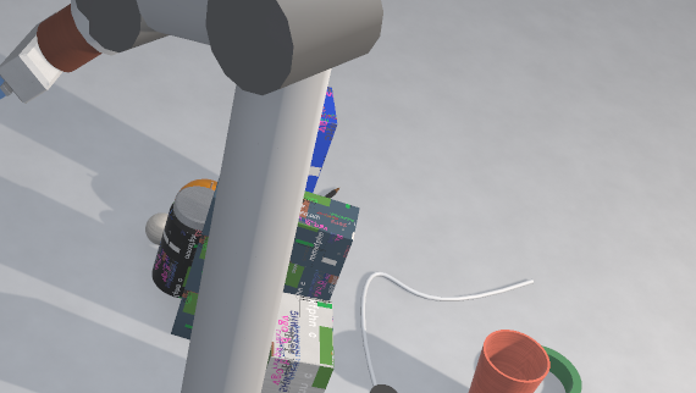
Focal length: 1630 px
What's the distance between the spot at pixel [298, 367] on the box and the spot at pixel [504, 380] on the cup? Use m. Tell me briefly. 0.28 m
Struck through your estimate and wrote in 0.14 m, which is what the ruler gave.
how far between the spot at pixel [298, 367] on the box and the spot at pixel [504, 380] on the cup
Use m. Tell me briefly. 0.14 m
